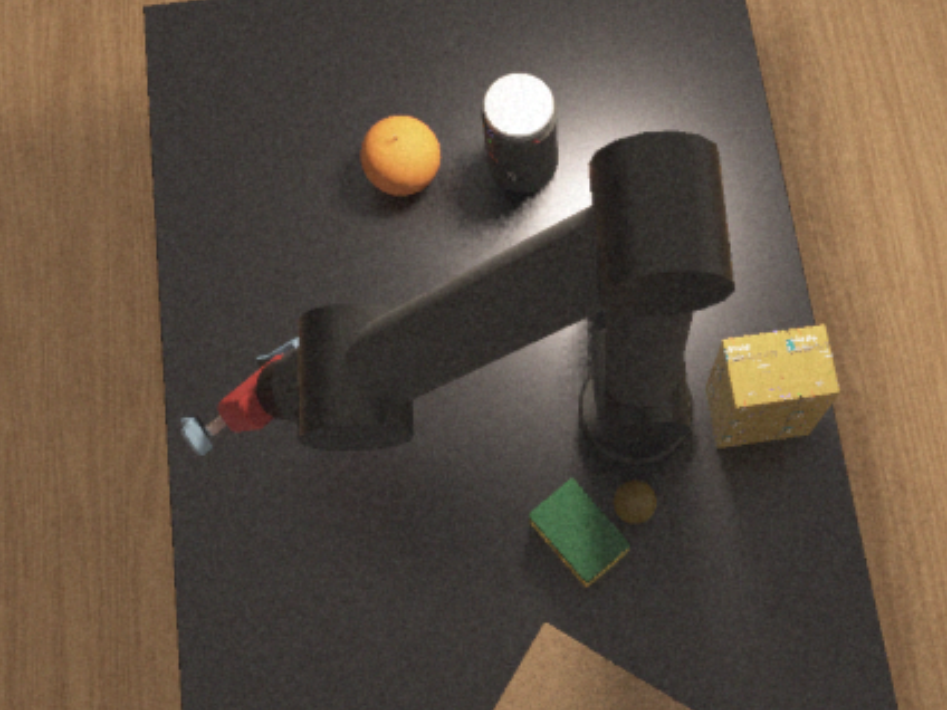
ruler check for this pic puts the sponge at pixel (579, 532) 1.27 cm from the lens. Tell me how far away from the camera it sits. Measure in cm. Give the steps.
1.27 cm can't be right, so I'll go by the picture.
Physical size ≈ 5.8 cm
Opposite edges: (557, 551), (602, 511)
Apparent size = √((602 - 557)² + (551 - 511)²) = 60 px
Focal length ≈ 1310 px
Depth = focal length × physical size / apparent size = 1310 × 5.8 / 60 = 126.6 cm
